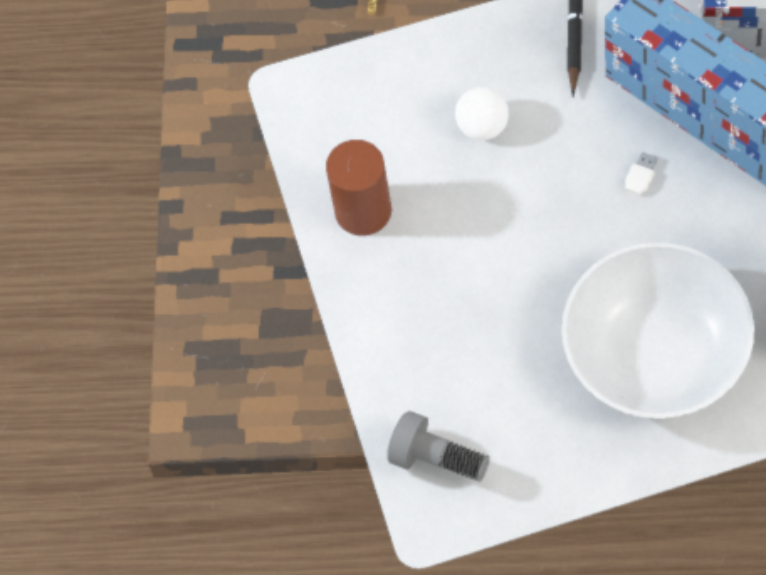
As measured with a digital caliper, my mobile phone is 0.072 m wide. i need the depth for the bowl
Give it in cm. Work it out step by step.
Real span ≈ 12.7 cm
Endpoints: (593, 394), (722, 265)
Apparent span = sqrt((722 - 593)^2 + (394 - 265)^2) = 182 px
Focal length ≈ 2730 px
Depth = focal length * real span / apparent span = 2730 * 12.7 / 182 = 190.5 cm
